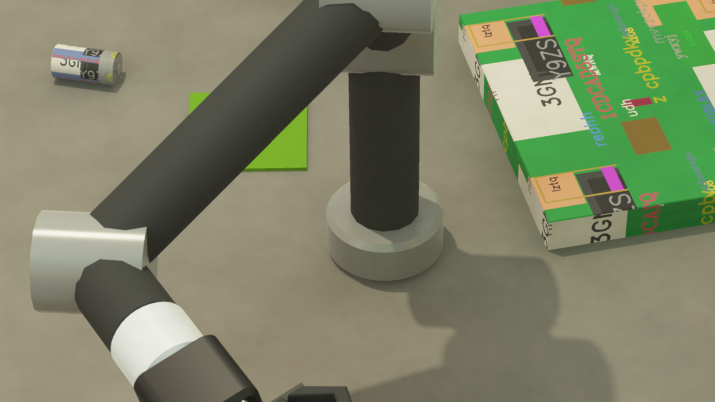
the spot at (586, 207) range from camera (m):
1.62
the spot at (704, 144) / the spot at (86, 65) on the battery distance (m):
0.47
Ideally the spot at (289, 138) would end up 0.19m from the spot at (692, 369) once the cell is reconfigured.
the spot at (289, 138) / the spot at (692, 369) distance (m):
0.37
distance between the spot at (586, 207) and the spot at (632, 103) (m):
0.12
